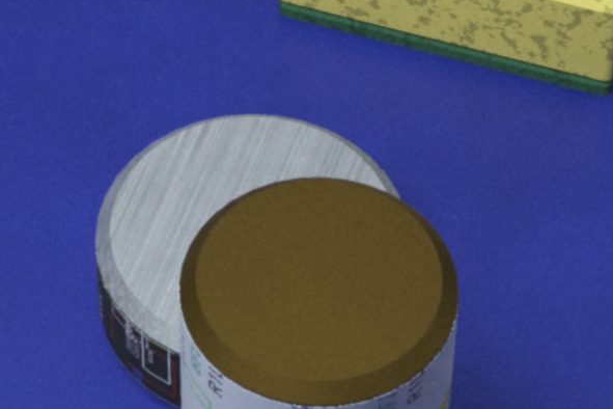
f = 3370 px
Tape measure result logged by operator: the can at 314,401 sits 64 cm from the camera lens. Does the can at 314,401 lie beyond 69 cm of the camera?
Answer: no
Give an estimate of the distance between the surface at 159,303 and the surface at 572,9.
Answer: 12.6 cm
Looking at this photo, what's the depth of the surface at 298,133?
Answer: 76.6 cm
